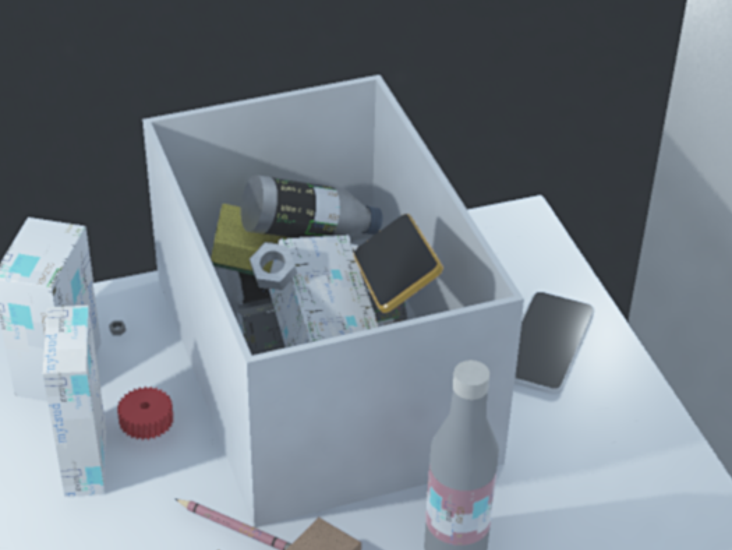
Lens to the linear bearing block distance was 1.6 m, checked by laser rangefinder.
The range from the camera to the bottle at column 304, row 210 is 1.57 m.
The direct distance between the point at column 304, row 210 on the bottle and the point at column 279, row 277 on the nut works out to 0.13 m.
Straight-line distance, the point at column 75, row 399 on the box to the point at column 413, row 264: 0.34 m.
